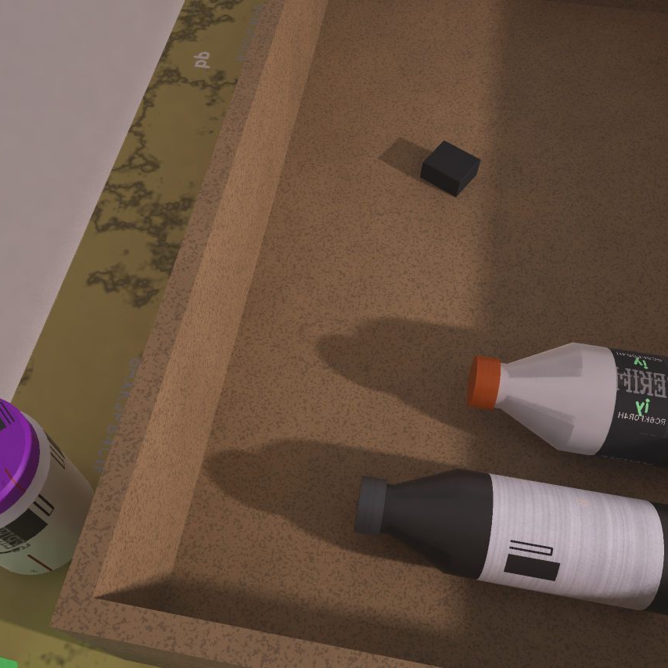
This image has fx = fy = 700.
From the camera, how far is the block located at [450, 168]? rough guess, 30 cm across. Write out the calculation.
True size ~ 3.5 cm
Edges: (429, 156), (471, 180)
Size in pixels = sqrt((471 - 429)**2 + (180 - 156)**2) = 48 px
Distance = focal length * true size / size in pixels = 700 * 3.5 / 48 = 51.0 cm
